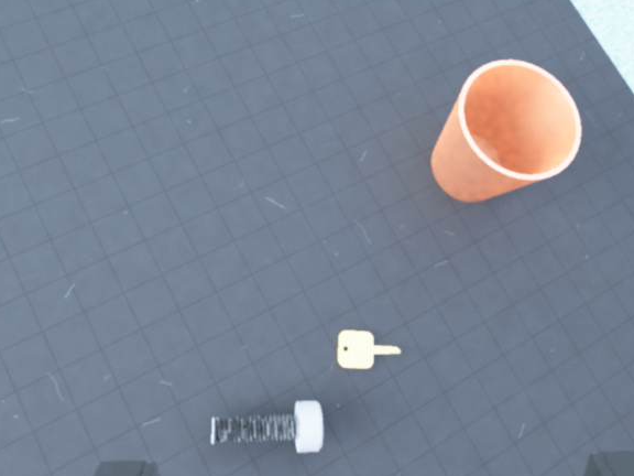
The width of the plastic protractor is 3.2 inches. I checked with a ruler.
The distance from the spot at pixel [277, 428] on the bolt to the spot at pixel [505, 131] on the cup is 10.7 inches.
